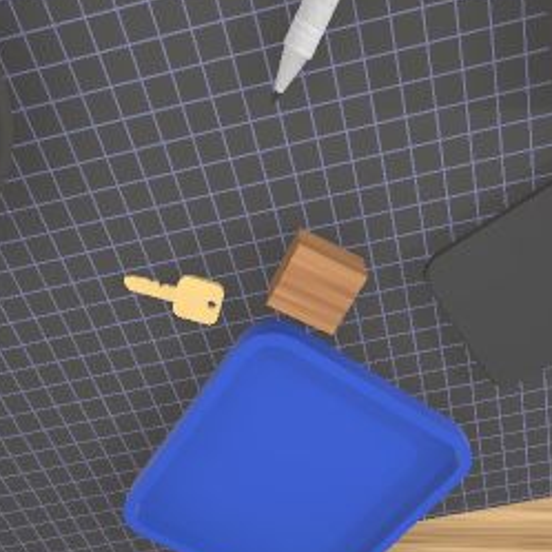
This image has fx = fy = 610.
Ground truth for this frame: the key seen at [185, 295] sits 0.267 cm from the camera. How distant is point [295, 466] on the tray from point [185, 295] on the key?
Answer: Approximately 0.106 m.
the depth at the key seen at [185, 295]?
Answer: It looks closer to 0.267 m, so I'd double-check that 0.267 cm.
